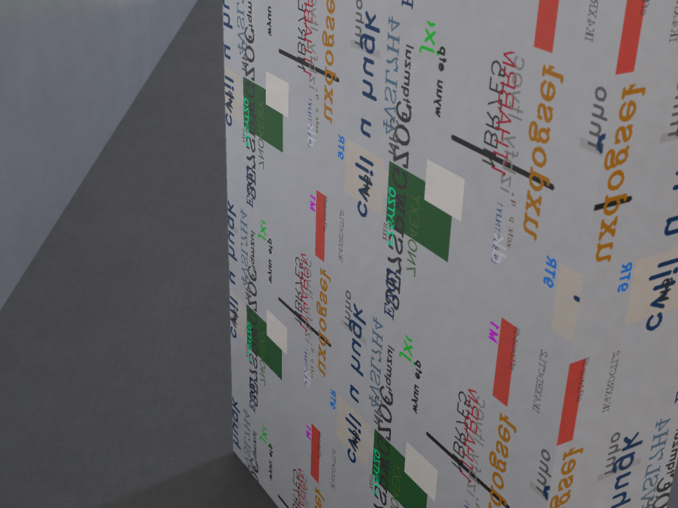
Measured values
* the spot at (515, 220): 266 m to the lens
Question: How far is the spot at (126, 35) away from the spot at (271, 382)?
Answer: 603 mm

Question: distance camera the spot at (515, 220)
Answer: 266 m can't be right. It looks like about 266 mm.

